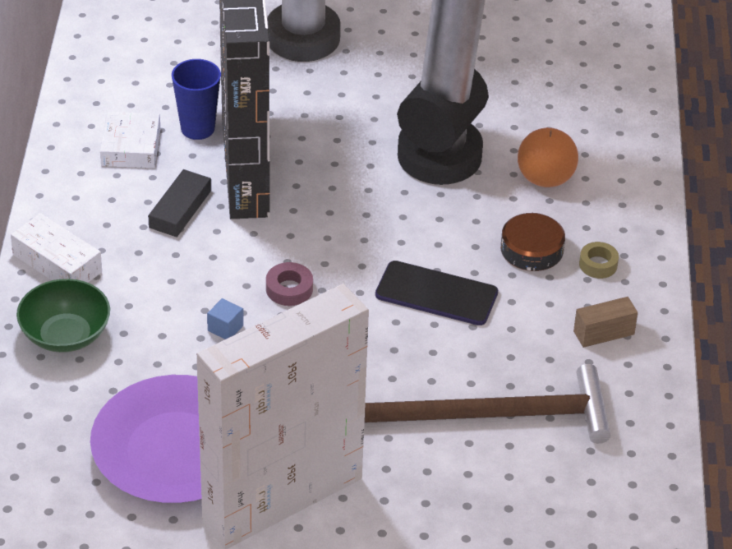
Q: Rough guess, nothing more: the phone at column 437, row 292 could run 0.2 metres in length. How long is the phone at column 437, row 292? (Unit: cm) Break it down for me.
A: Depth ≈ 298.4 cm
Opposite edges: (381, 278), (492, 307)
Apparent size = √((492 - 381)² + (307 - 278)²) = 115 px
Focal length ≈ 2270 px
Real size = depth × apparent size / focal length = 298.4 × 115 / 2270 = 15.1 cm
